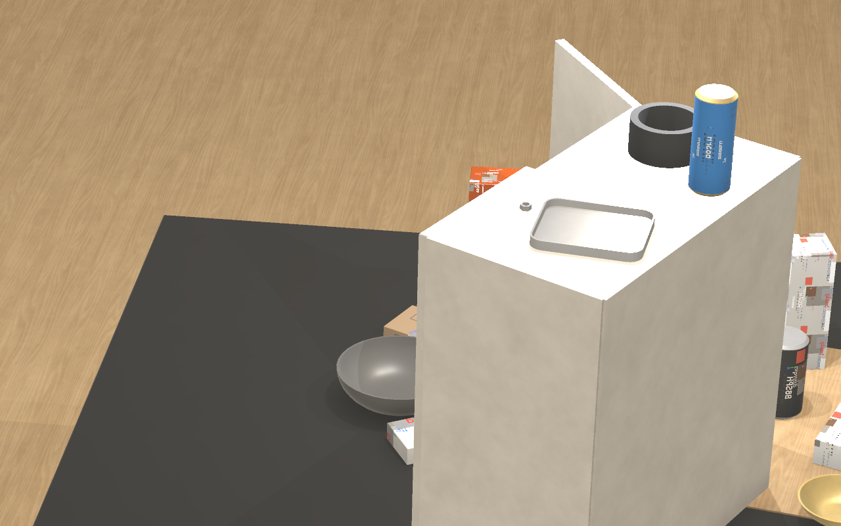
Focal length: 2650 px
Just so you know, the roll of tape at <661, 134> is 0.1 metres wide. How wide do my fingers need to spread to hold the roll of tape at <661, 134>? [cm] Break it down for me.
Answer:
Real span = 10.0 cm (from the question)
No estimate is needed, so the answer is 10.0 cm.
